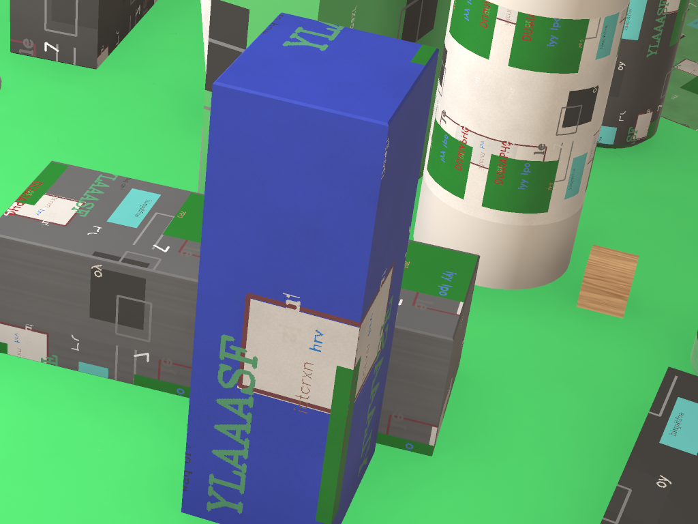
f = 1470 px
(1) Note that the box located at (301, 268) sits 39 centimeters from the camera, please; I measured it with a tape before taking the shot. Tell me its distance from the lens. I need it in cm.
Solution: 39 centimeters
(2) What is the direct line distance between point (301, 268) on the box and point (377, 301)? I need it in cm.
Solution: ~3.1 centimeters
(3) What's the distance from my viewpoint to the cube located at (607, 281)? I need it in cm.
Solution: ~56.2 centimeters
